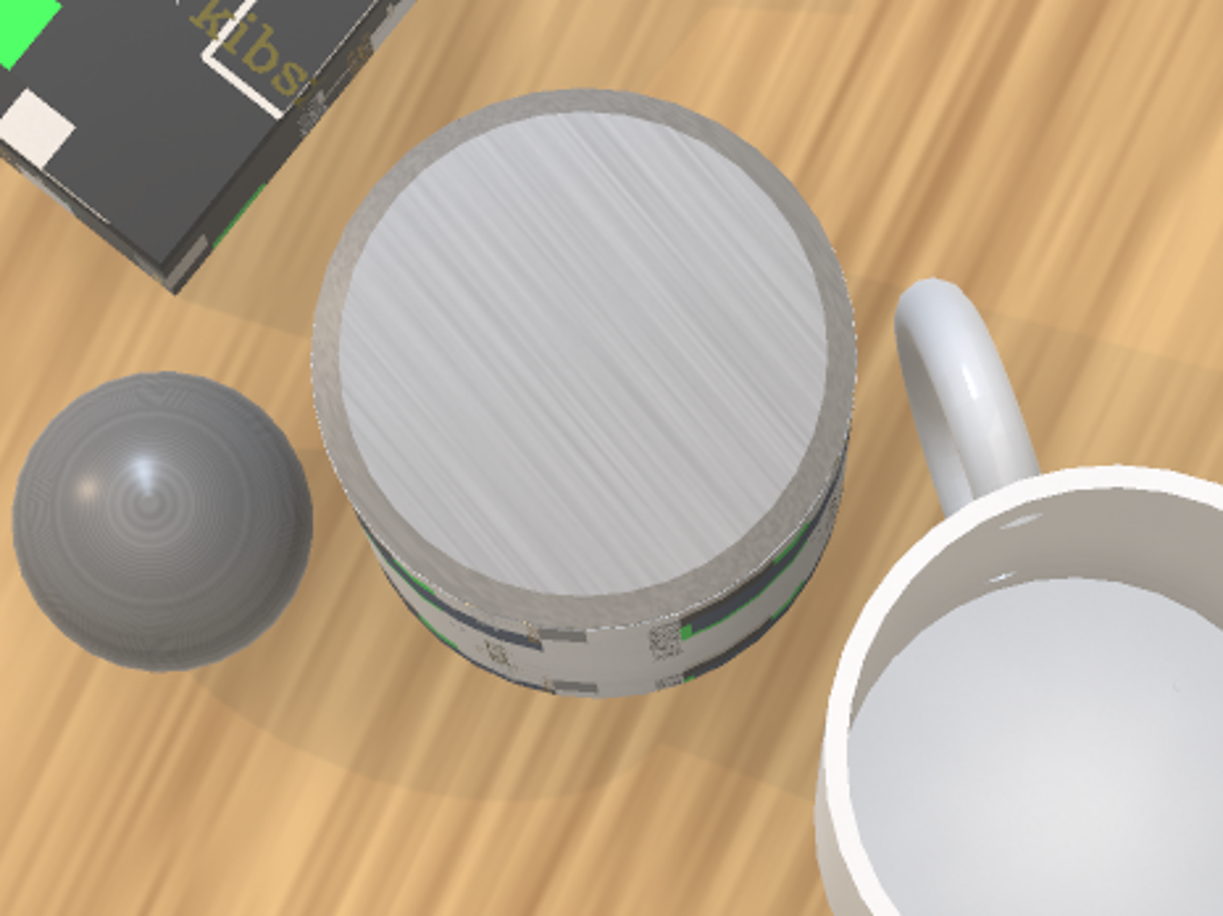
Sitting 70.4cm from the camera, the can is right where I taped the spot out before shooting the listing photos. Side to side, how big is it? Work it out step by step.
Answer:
Distance ≈ 70.4 cm (your figure)
Endpoints: (354, 505), (840, 272)
Size in the image = √((840 - 354)² + (505 - 272)²) = 539 px
Focal length ≈ 6600 px
Physical size = distance × size in the image / focal length = 70.4 × 539 / 6600 = 5.7 cm
